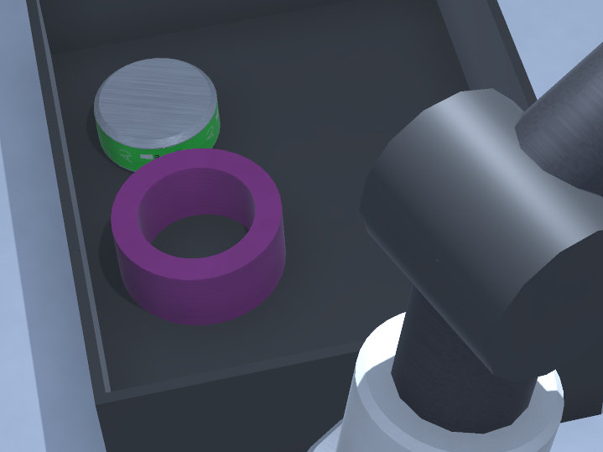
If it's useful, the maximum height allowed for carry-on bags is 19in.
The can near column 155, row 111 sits 50.2in from the camera.
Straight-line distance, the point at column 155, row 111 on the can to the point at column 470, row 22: 8.8in.
